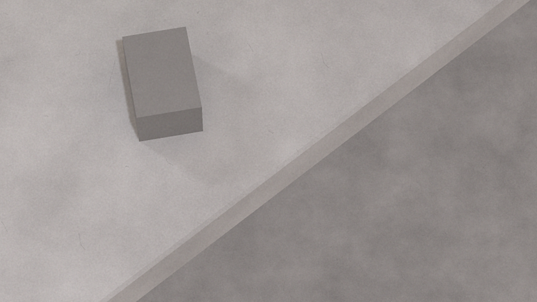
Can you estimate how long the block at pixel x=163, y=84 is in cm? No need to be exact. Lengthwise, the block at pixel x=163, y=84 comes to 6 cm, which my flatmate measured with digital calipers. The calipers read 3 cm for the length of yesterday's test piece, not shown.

6 cm

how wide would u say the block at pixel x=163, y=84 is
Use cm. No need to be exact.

4 cm

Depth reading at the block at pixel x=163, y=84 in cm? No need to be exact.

109 cm

